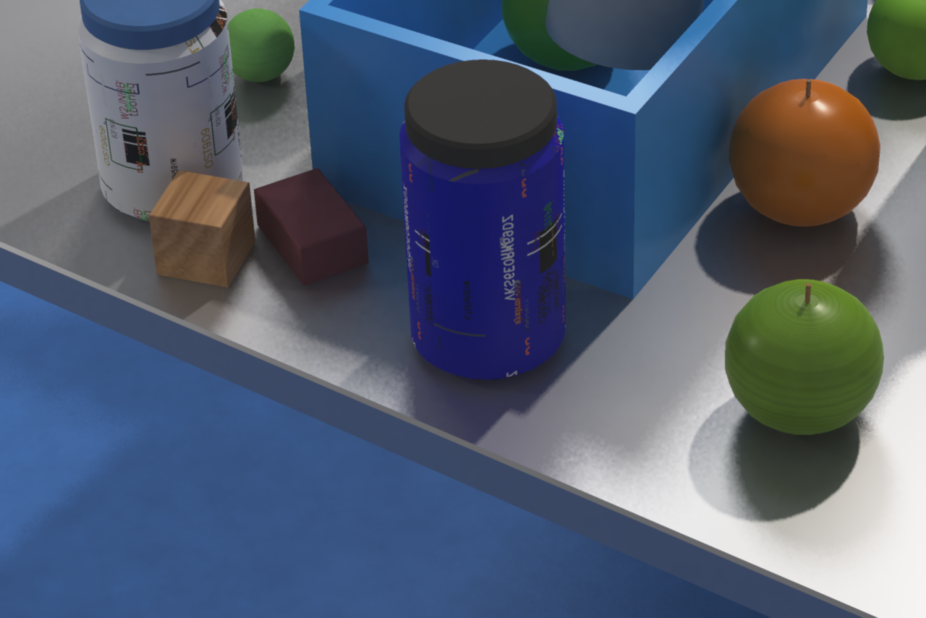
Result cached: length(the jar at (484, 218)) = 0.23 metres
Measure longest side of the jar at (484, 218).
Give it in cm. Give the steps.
Real span ≈ 23.0 cm (as stated)
There's nothing to calculate: the length is 23.0 cm.
